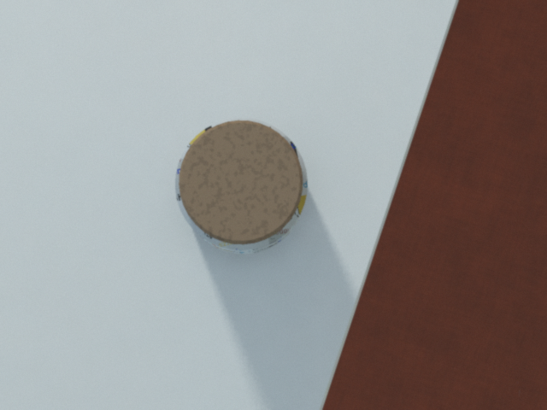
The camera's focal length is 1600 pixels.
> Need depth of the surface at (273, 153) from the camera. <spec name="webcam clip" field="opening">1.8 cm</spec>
approx. 102.7 cm
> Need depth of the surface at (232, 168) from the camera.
approx. 102.6 cm
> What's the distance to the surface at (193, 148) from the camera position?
approx. 102.7 cm
